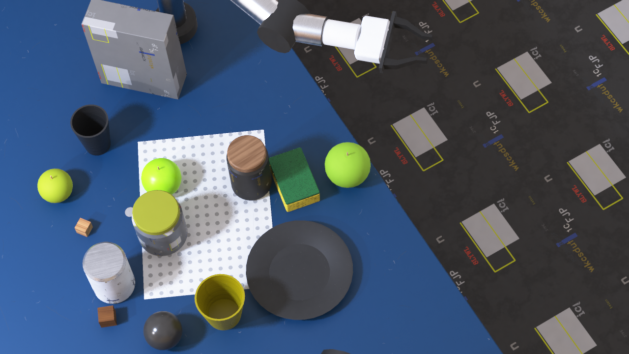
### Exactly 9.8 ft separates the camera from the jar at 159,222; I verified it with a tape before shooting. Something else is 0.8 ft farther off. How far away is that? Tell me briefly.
That comes to 10.6 ft.

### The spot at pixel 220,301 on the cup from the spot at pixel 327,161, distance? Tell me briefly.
It comes to 1.3 ft.

